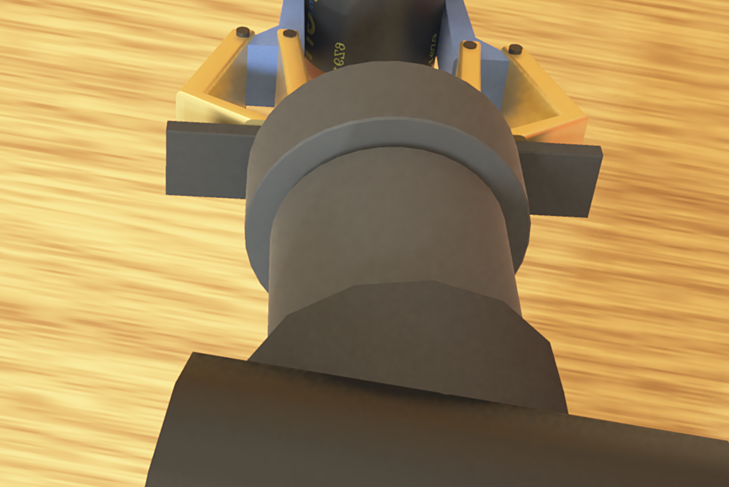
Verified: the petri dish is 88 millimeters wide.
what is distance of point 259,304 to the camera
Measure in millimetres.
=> 656
